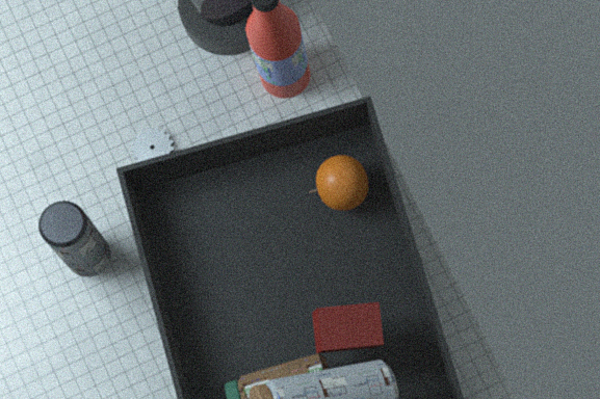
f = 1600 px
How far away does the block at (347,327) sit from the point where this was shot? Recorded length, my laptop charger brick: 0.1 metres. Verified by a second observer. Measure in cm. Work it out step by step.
Actual span: about 7.4 cm
Opposite edges: (314, 331), (381, 324)
Apparent span = sqrt((381 - 314)^2 + (331 - 324)^2) = 67 px
Distance = focal length * actual span / apparent span = 1600 * 7.4 / 67 = 176.7 cm
